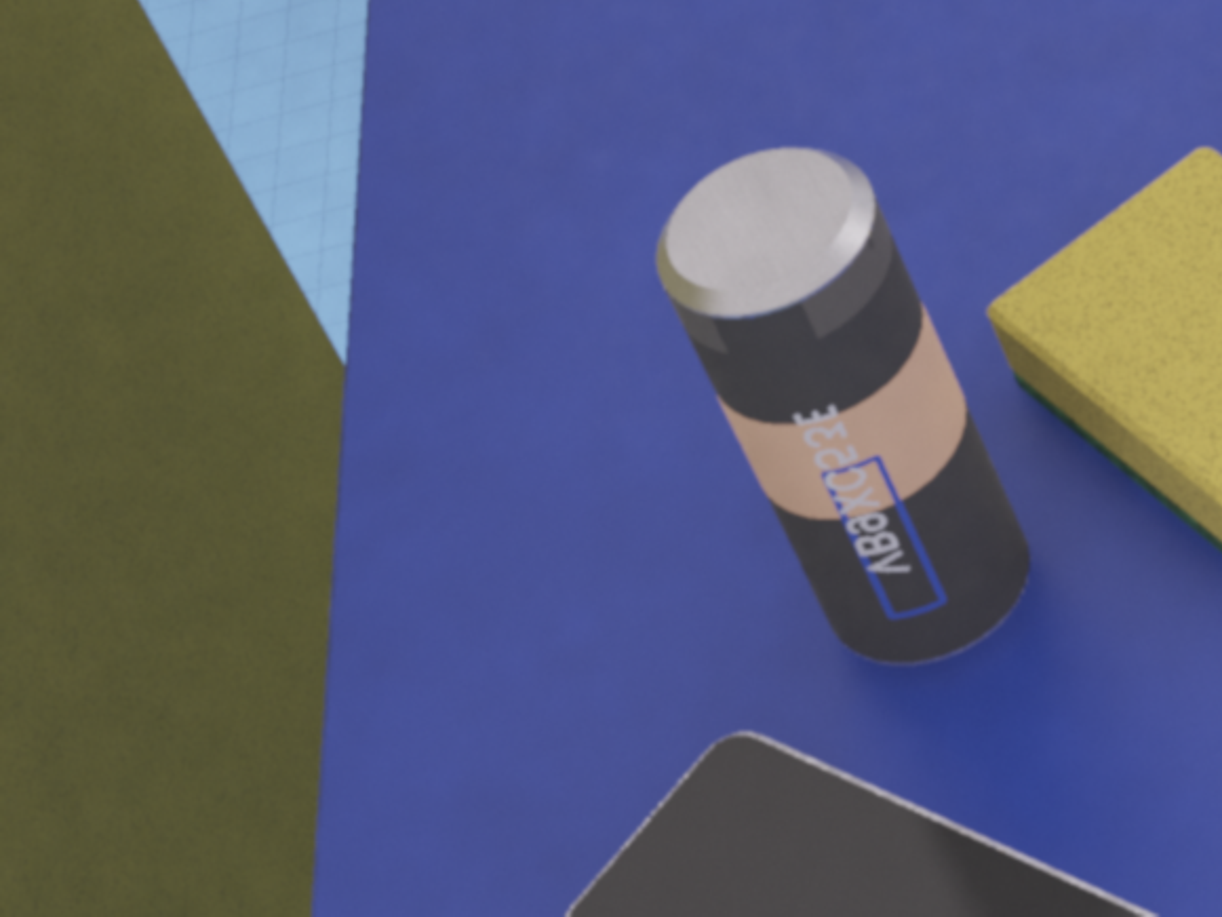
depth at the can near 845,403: 115.7 cm
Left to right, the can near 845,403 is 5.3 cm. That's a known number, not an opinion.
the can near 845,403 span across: 5.3 cm
